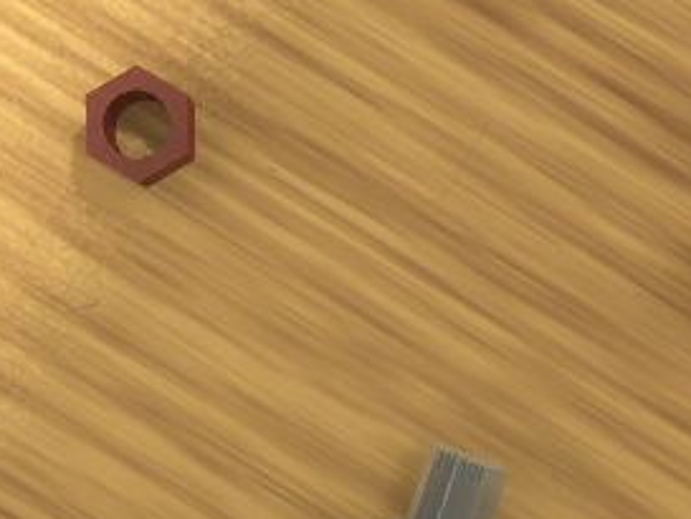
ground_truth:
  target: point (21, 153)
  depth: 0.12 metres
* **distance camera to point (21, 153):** 0.12 metres
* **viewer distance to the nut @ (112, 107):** 0.115 metres
